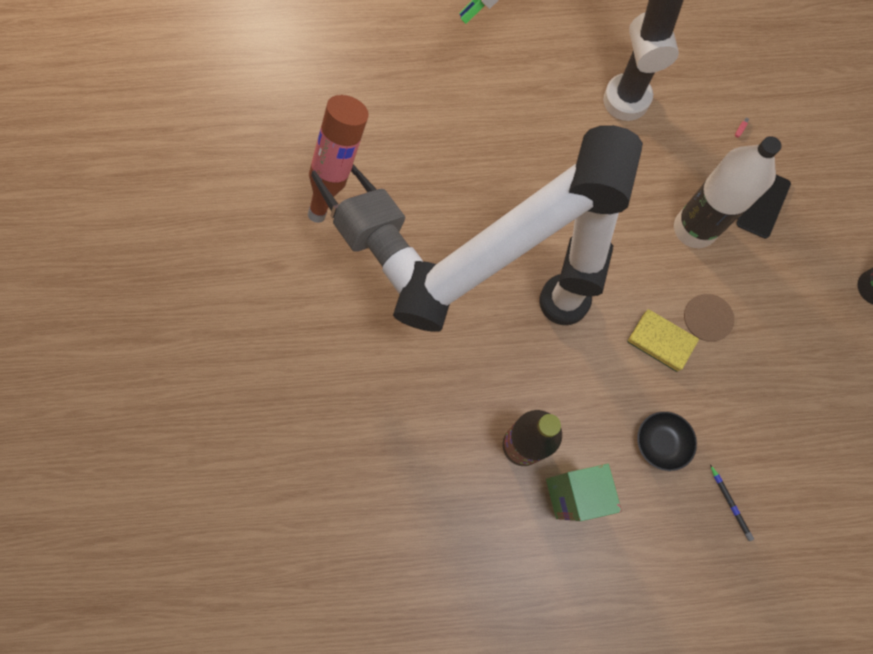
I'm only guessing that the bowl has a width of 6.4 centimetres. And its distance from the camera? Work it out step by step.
Real span: about 10.4 cm
Edges: (637, 441), (697, 441)
Span in the image = 697 - 637 = 60 px
Focal length: about 660 px
Distance = focal length * real span / span in the image = 660 * 10.4 / 60 = 114.4 cm
